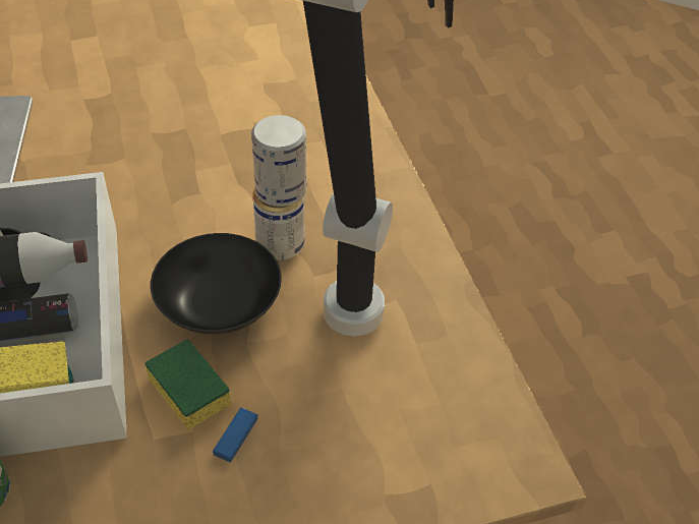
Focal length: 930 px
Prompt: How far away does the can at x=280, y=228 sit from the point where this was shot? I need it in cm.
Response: 134 cm

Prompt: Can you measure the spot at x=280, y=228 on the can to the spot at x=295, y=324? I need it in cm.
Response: 14 cm

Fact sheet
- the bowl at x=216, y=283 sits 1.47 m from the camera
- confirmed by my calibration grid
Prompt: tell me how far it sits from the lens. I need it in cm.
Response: 147 cm

